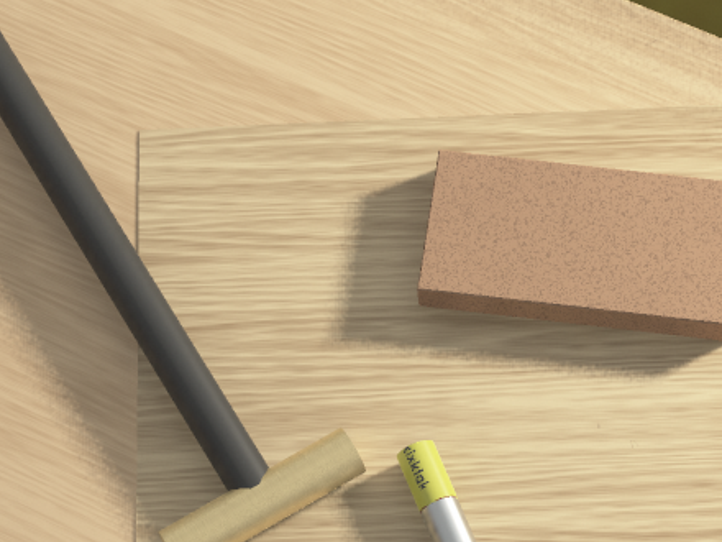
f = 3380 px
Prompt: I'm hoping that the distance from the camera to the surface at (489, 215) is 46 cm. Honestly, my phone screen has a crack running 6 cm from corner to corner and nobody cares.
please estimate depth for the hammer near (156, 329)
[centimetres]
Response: 179

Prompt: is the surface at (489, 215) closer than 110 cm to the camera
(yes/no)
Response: no

